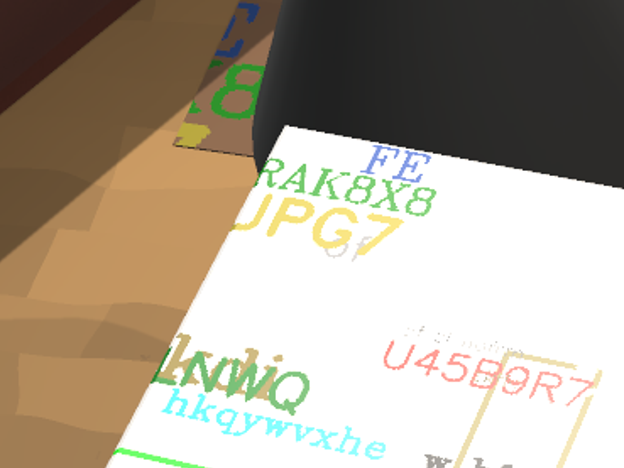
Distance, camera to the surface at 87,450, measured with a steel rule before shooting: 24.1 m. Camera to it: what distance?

I think there's been a mix-up: it looks like 24.1 inches, not 24.1 m.

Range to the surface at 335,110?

17.2 inches

